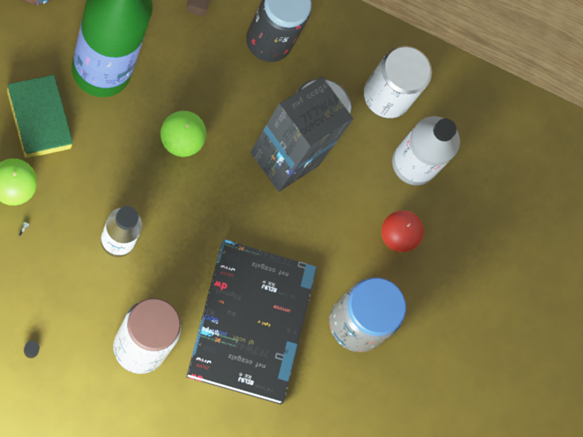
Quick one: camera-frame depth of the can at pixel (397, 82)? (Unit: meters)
2.37
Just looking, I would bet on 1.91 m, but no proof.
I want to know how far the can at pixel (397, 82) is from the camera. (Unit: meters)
2.37
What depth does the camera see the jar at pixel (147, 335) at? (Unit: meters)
2.17
